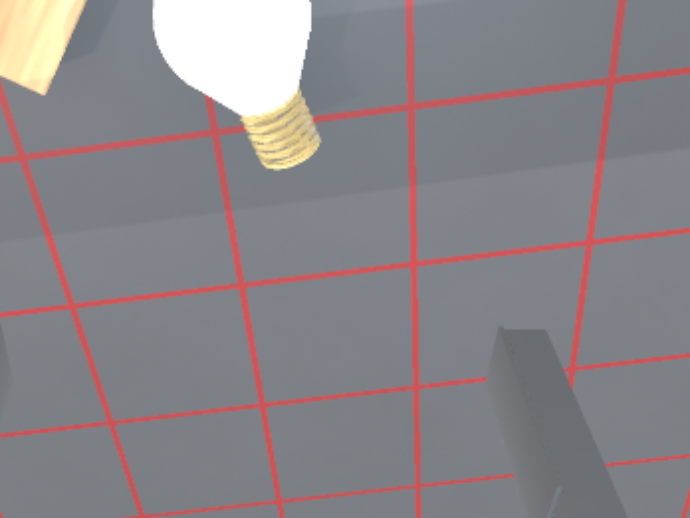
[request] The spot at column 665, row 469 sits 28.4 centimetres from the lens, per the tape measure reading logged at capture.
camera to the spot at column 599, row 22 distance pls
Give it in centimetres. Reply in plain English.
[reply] The camera depth at the spot at column 599, row 22 is 18.8 centimetres.
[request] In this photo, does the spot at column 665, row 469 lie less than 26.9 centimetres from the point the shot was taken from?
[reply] no
